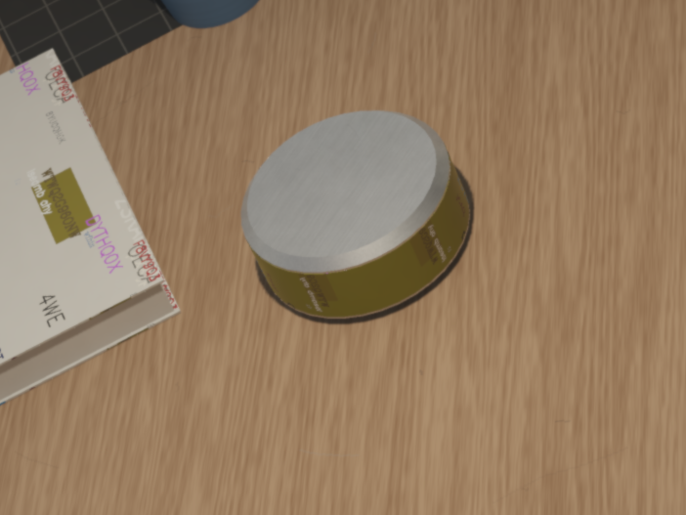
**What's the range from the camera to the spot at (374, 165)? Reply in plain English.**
That's 45.3 in.

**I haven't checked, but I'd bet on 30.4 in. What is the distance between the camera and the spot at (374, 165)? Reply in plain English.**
Around 45.3 in.

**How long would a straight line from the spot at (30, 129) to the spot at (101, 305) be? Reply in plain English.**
I'd say 4.7 in.

